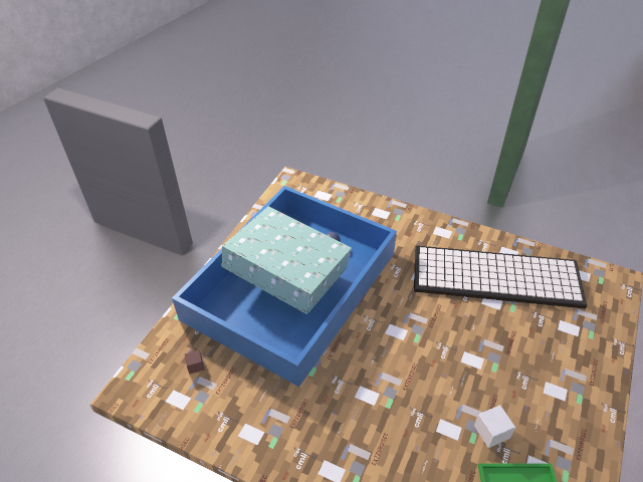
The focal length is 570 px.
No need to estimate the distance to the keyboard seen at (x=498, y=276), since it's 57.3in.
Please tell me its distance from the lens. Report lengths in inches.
57.3in

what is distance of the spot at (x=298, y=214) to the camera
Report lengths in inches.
about 64.4in

